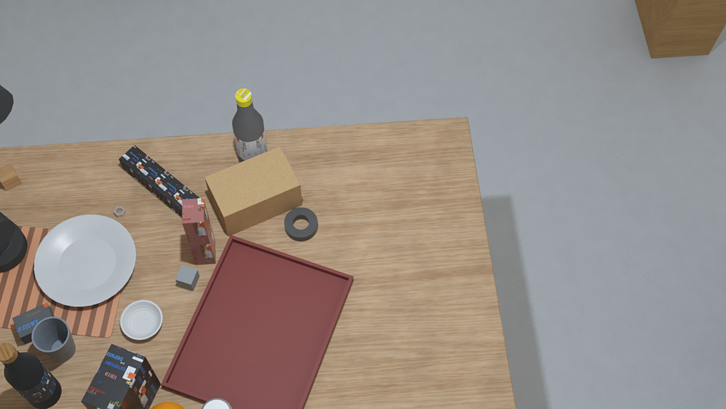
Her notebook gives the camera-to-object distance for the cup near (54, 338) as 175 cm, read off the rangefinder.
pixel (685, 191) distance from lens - 293 cm
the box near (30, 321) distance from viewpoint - 174 cm
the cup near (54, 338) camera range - 175 cm
